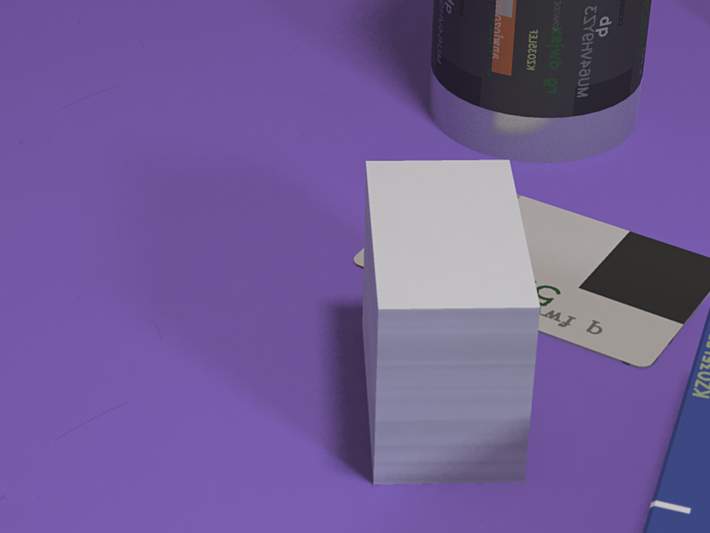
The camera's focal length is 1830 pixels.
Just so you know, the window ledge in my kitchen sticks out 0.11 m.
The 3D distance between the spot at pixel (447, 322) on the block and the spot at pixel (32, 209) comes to 0.16 m.
